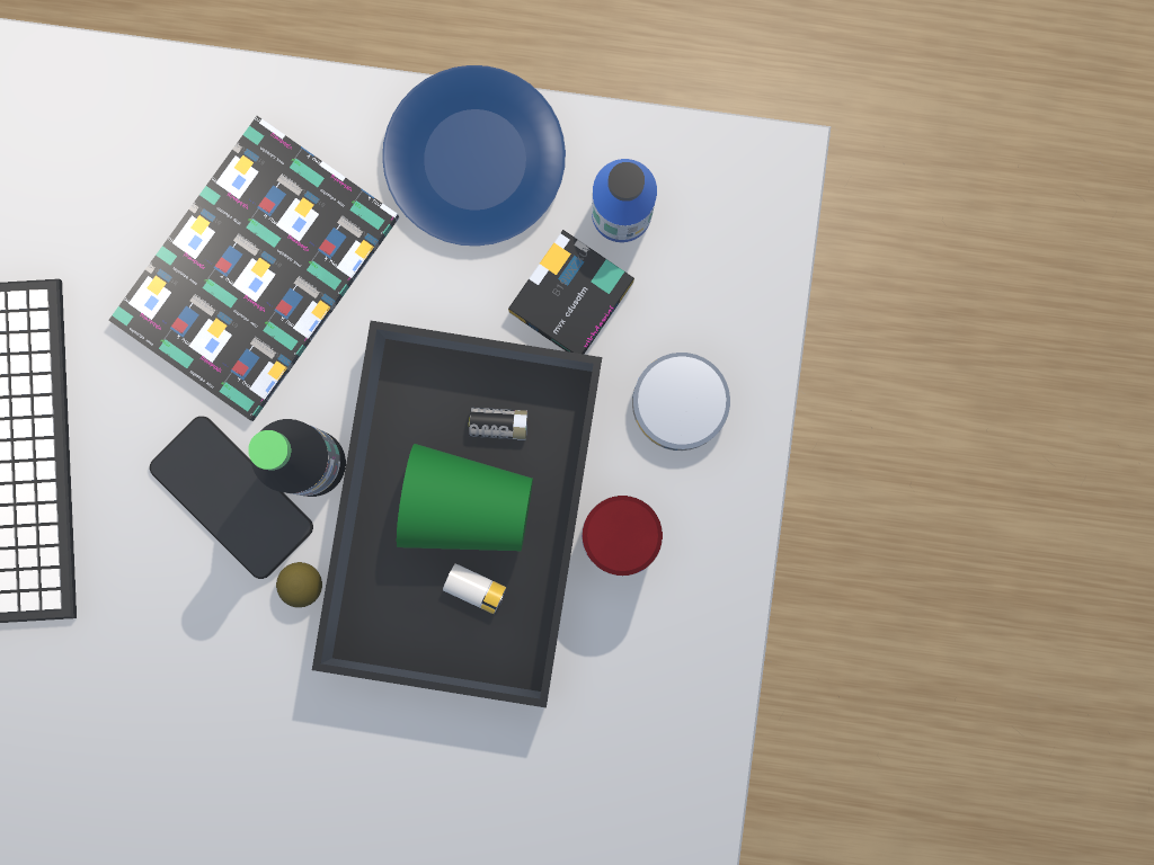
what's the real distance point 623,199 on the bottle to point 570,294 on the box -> About 0.13 m
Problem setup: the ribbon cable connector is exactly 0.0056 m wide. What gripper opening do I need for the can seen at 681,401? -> About 0.08 m
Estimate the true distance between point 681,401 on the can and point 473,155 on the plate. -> About 0.29 m
